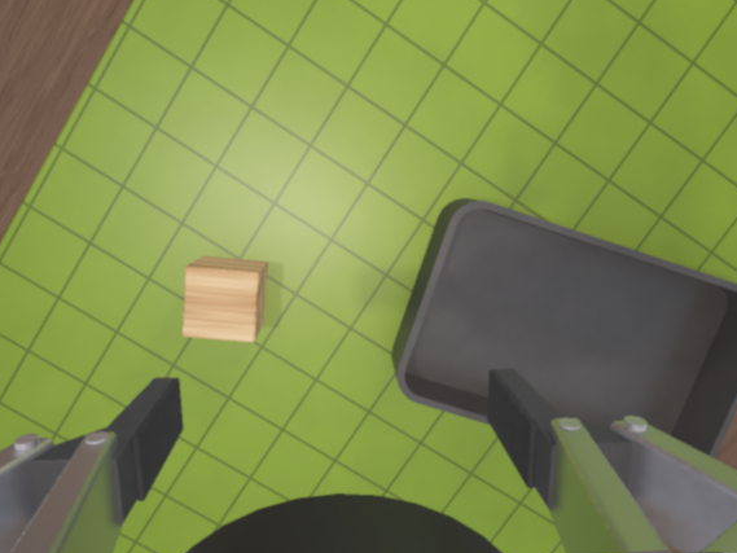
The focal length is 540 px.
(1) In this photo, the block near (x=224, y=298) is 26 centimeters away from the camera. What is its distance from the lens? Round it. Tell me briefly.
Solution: The z-distance from the camera to the block near (x=224, y=298) is 26 centimeters.
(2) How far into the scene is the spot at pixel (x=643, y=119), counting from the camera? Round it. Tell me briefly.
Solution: Along the camera's viewing axis, the spot at pixel (x=643, y=119) is 29 centimeters out.
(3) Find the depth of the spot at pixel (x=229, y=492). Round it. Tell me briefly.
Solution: The z-distance from the camera to the spot at pixel (x=229, y=492) is 32 centimeters.
